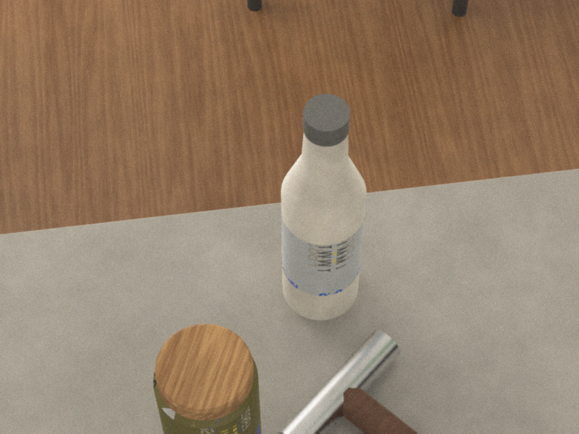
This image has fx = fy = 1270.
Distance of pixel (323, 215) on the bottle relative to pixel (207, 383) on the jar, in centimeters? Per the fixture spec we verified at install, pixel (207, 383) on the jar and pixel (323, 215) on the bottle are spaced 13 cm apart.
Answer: That's given as 13 cm.
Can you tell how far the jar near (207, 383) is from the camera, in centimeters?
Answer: It's 72.3 cm away.
